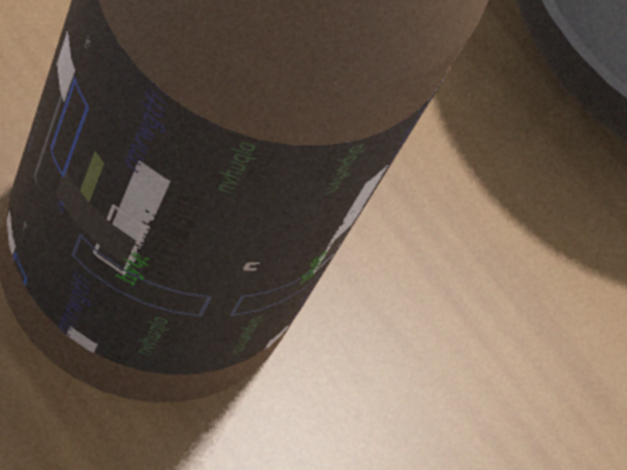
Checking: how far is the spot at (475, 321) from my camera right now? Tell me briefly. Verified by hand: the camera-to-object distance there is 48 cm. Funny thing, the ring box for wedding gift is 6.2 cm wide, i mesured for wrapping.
Using the given value, 48 cm.

